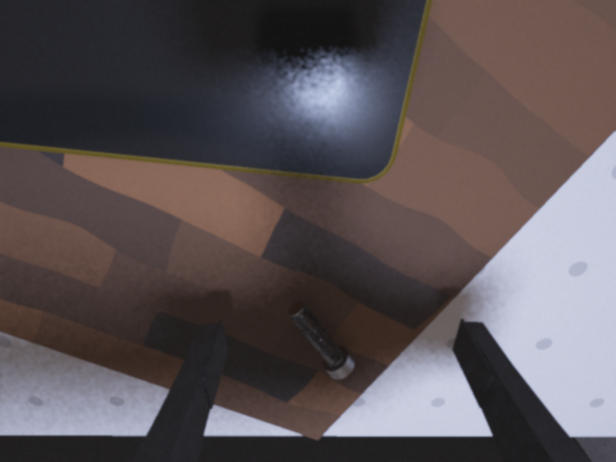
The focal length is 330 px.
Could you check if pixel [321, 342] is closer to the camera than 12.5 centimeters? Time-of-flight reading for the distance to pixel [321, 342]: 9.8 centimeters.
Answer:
Yes
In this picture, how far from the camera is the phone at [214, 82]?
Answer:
Around 6.7 centimeters
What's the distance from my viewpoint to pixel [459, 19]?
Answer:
Around 6.7 centimeters
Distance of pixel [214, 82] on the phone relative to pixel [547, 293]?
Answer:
Around 10.7 centimeters
